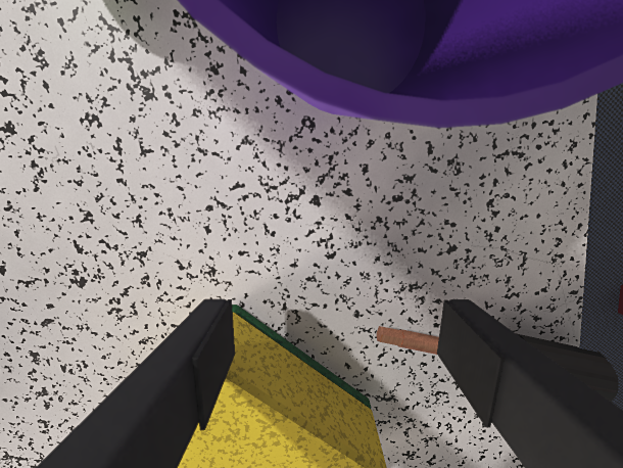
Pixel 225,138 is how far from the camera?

Maybe 11.7 cm.

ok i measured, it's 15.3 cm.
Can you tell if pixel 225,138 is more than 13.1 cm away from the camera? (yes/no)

yes

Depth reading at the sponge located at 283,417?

Depth: 13.6 cm.

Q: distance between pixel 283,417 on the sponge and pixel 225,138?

I get 14.4 cm.

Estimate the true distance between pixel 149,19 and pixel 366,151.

It comes to 12.4 cm.

